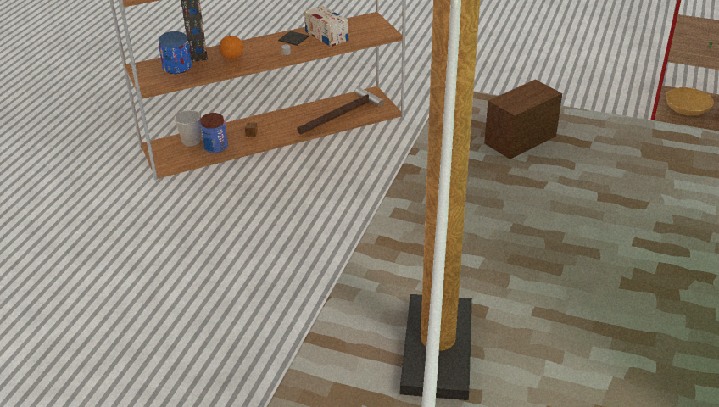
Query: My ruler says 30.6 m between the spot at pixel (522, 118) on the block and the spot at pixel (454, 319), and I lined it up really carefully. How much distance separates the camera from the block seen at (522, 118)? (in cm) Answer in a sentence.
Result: It's about 91.1 cm away.
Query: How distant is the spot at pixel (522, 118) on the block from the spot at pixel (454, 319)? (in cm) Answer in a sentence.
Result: Roughly 30.6 cm. The 30.6 m figure must have the wrong number or unit.
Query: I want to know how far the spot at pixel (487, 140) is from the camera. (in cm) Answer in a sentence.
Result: The camera is 95.2 cm from the spot at pixel (487, 140).
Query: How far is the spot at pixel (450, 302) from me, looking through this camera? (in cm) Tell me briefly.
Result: 66.6 cm from the camera.
